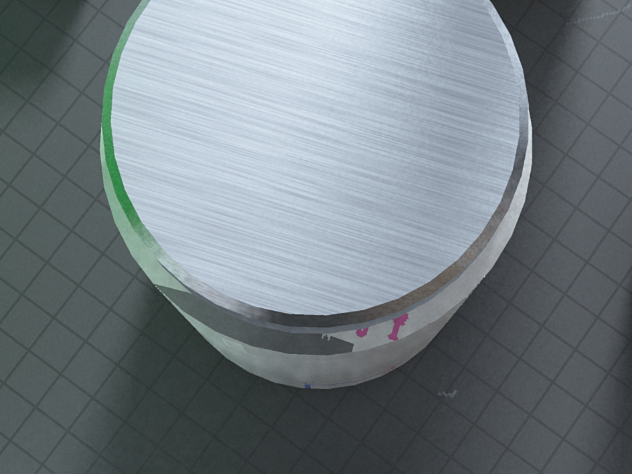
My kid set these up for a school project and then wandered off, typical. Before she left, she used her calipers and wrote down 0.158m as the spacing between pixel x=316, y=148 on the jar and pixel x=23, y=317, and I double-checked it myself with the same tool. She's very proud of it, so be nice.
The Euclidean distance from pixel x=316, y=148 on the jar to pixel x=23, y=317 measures 0.158m.
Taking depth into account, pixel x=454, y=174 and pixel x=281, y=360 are 0.06m apart.
